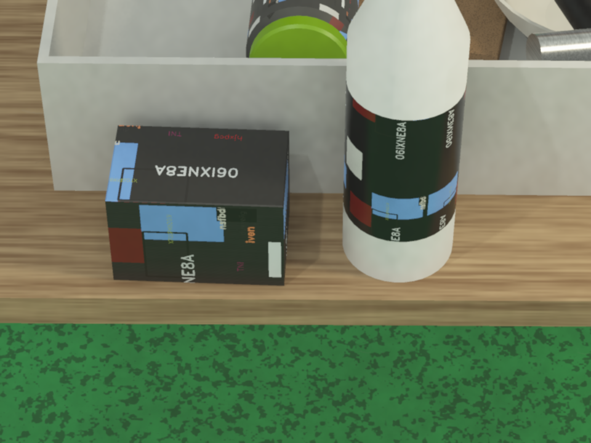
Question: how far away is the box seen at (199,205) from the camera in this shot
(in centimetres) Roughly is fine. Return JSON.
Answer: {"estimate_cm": 121}

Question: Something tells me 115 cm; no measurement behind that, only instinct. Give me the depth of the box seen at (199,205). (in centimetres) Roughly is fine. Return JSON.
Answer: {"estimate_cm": 121}

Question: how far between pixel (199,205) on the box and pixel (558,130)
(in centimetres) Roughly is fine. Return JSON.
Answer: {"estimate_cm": 26}

